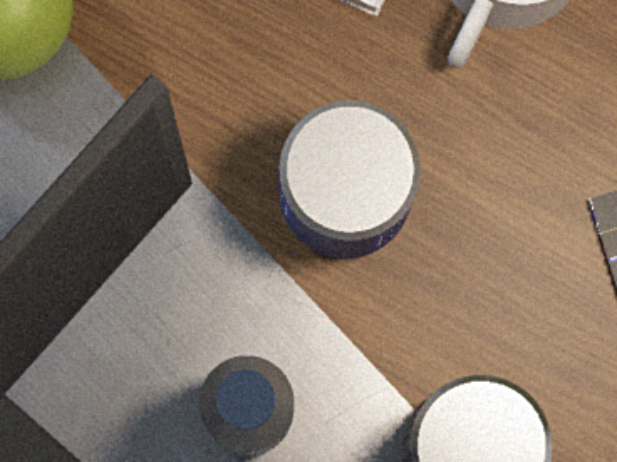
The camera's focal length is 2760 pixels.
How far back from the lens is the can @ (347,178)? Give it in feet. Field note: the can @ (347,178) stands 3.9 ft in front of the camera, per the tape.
3.9 ft
